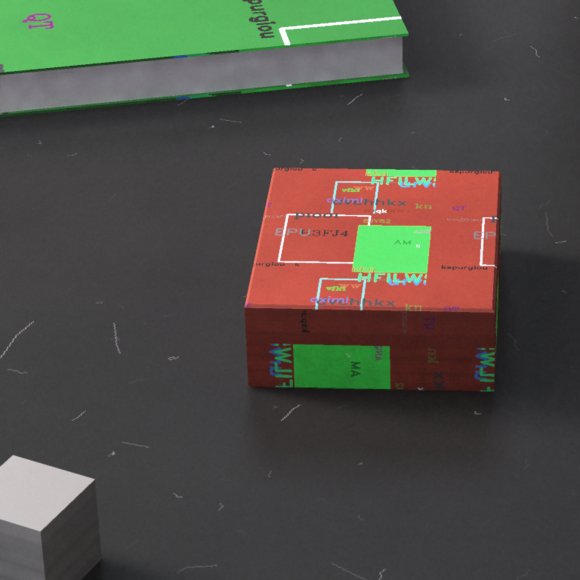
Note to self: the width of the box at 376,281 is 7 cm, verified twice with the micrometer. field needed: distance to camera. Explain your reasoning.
Actual span: about 7.0 cm (your figure)
Opposite edges: (250, 276), (498, 281)
Span in pixels = sqrt((498 - 250)^2 + (281 - 276)^2) = 248 px
Focal length: about 2590 px
Distance from the camera = focal length * actual span / span in pixels = 2590 * 7.0 / 248 = 73.1 cm
